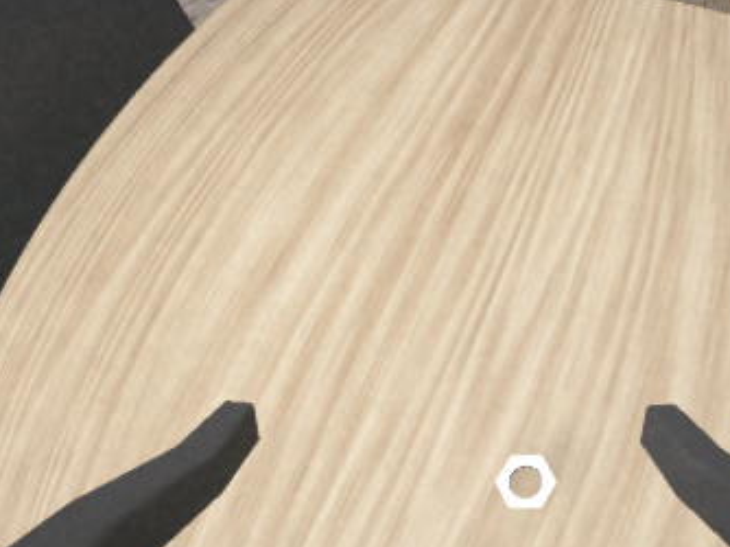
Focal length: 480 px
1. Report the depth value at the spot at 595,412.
13.9 centimeters
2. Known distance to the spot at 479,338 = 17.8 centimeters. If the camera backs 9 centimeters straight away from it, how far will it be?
26.8 centimeters
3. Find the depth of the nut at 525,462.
14.2 centimeters
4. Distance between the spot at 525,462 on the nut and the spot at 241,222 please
18.4 centimeters
